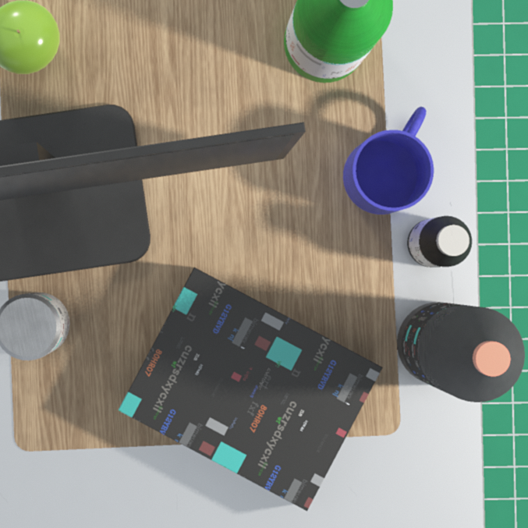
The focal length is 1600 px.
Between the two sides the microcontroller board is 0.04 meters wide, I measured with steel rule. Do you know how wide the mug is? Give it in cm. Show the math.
Depth ~ 163.8 cm
Edge pixels: (349, 197), (427, 149)
Size in the image = sqrt((427 - 349)**2 + (197 - 149)**2) = 92 px
True size = depth * size in the image / focal length = 163.8 * 92 / 1600 = 9.4 cm
